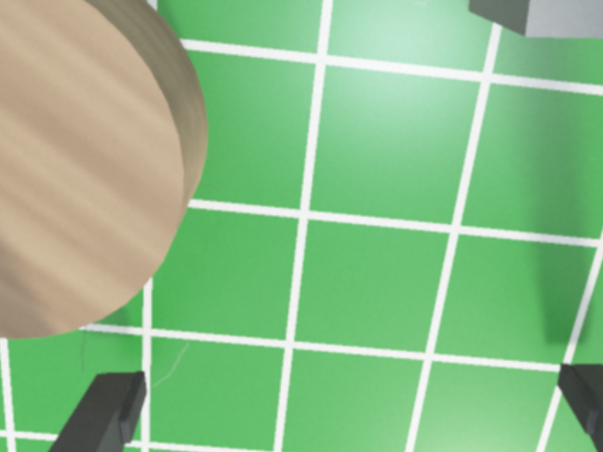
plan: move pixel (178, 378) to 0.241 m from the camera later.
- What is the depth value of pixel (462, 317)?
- 0.125 m
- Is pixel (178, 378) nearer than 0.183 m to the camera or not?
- yes
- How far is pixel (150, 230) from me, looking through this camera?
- 0.093 m
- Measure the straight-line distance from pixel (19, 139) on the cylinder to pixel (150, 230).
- 0.021 m
